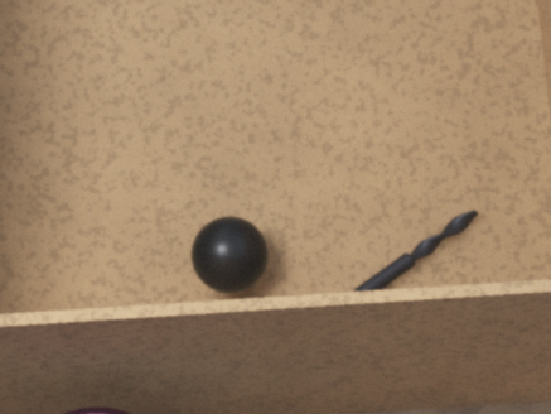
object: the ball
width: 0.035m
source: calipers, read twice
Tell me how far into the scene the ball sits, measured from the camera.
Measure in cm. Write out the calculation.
True size ≈ 3.5 cm (given)
Edges: (202, 227), (256, 282)
Apparent size = √((256 − 202)² + (282 − 227)²) = 77 px
Focal length ≈ 1710 px
Distance = focal length × true size ÷ apparent size = 1710 × 3.5 ÷ 77 = 77.7 cm
